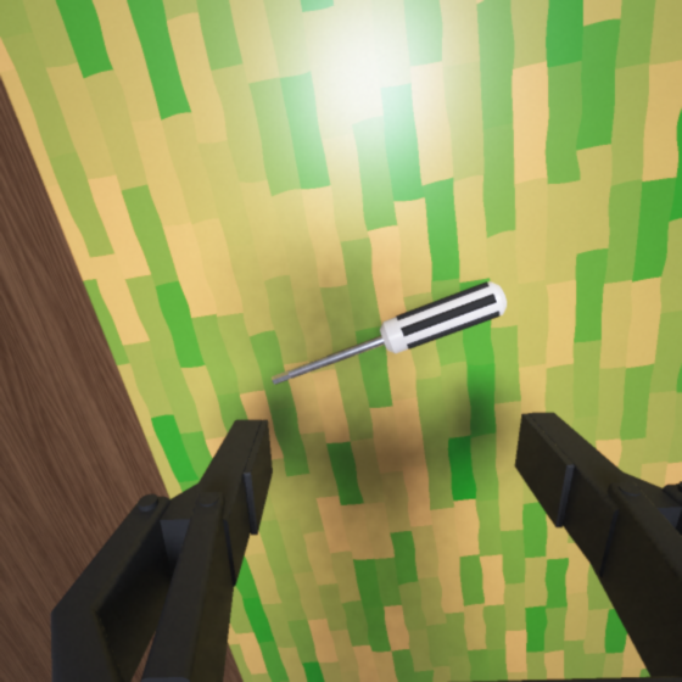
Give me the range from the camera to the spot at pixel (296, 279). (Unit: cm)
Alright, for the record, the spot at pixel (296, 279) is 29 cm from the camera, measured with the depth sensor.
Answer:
29 cm
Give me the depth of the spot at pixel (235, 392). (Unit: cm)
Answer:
About 32.4 cm
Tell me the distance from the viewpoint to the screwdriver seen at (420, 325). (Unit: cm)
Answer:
About 27.3 cm
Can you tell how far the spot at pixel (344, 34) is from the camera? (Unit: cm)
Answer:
About 23.8 cm
